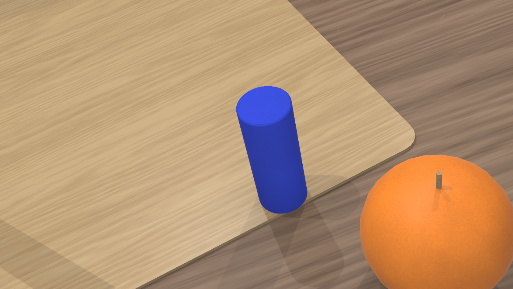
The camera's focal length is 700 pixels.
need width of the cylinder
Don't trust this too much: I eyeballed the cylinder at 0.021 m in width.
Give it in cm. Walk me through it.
Distance ≈ 37.3 cm
Endpoints: (248, 156), (298, 143)
Size in pixels = √((298 - 248)² + (156 - 143)²) = 52 px
Real size = distance · size in pixels / focal length = 37.3 · 52 / 700 = 2.8 cm
